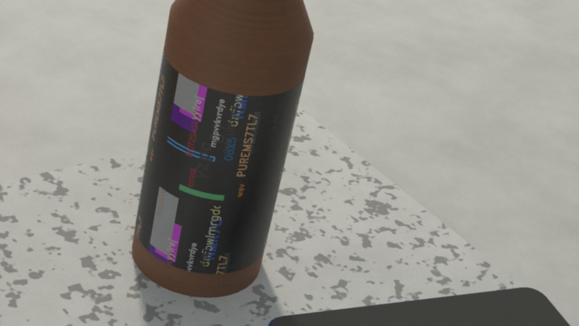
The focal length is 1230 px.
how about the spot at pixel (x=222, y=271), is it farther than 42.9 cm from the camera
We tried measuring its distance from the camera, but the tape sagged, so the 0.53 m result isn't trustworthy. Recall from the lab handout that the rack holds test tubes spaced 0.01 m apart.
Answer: yes
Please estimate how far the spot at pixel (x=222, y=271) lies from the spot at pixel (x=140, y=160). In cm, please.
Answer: 12.2 cm
